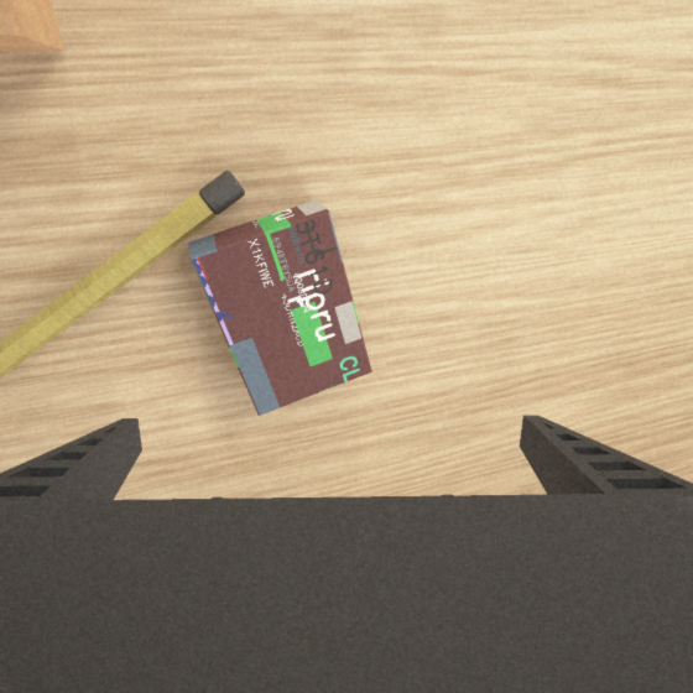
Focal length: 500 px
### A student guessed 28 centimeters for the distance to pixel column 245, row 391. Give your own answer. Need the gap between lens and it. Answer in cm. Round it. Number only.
23

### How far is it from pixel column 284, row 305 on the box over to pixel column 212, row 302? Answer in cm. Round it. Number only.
3

